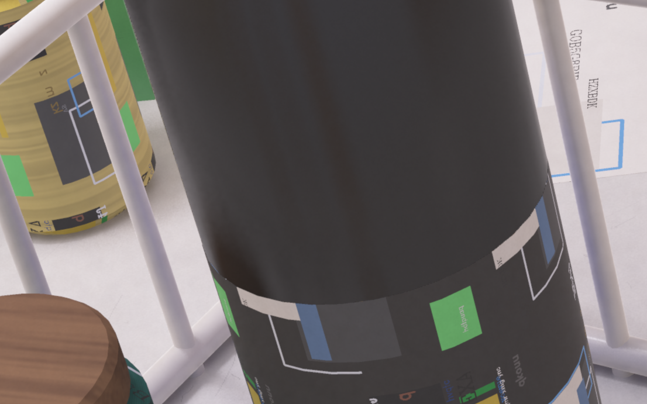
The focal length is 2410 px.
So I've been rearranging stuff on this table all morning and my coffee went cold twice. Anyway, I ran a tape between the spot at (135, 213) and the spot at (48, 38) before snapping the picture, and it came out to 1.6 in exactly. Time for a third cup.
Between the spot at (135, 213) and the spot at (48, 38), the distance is 1.6 in.
